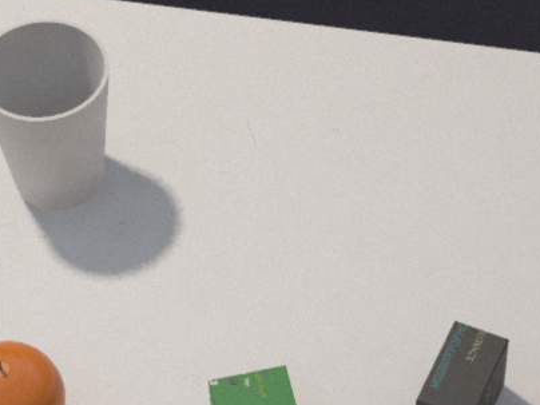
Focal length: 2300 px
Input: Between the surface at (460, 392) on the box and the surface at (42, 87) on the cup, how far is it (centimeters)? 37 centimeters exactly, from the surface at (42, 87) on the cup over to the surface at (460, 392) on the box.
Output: Going straight from the surface at (42, 87) on the cup to the surface at (460, 392) on the box covers 37 centimeters.
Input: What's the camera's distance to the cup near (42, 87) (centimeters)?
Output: Measured from the camera, the cup near (42, 87) is 157 centimeters away.
